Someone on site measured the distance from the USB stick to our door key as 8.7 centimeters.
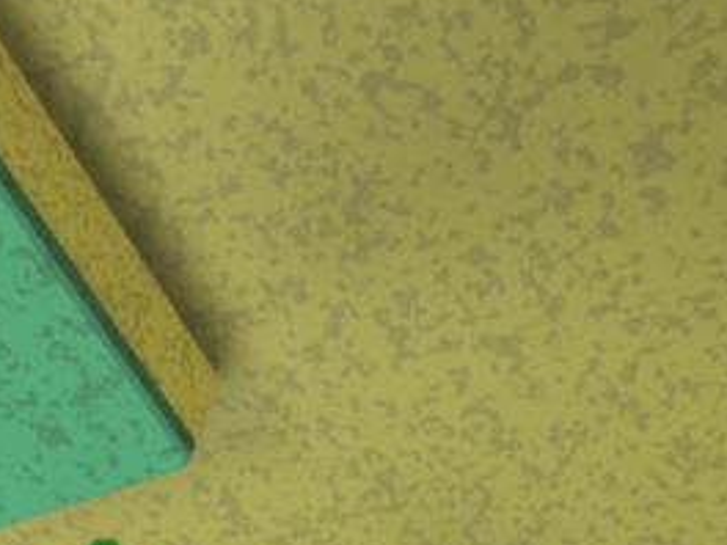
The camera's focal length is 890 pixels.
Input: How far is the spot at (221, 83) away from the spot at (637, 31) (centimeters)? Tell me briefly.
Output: They're about 7.4 centimeters apart.
